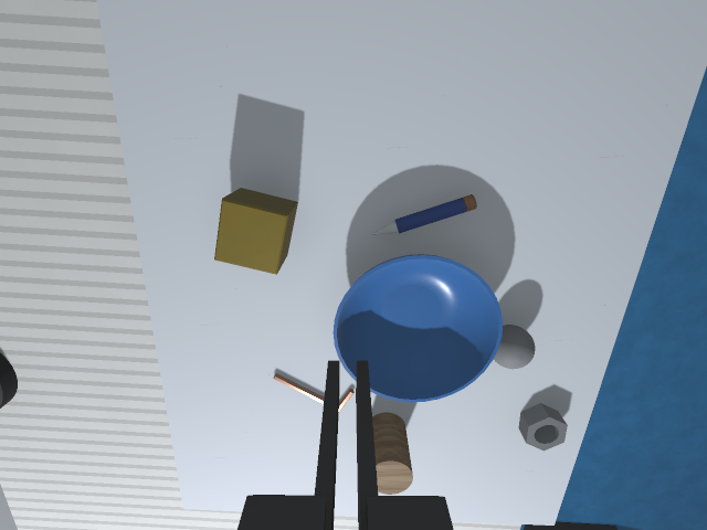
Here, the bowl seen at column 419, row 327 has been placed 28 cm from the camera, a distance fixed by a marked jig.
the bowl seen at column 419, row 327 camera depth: 28 cm.
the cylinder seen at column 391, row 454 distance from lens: 27.3 cm.
